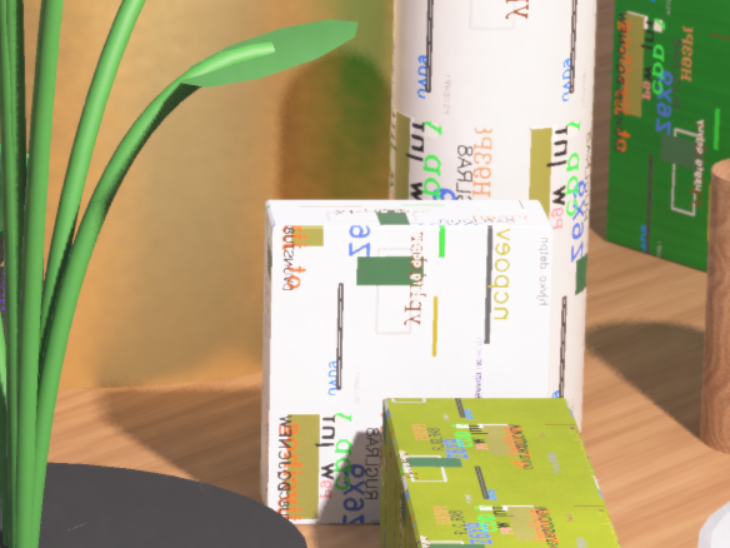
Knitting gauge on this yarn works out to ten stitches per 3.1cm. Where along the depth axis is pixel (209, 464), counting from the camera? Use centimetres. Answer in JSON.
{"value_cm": 133.7}

